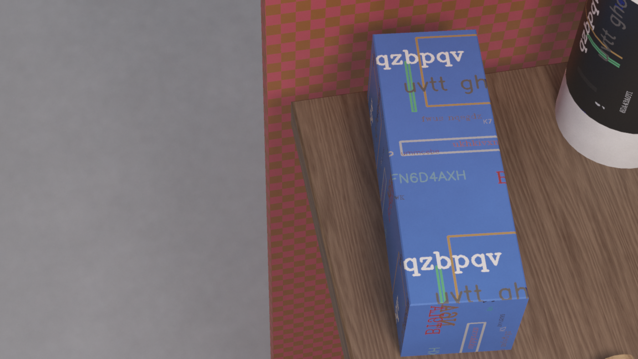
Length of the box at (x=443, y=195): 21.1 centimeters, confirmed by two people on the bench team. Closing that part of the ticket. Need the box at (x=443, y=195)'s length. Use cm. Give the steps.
Physical size ≈ 21.1 cm, as given
Answer: 21.1 cm
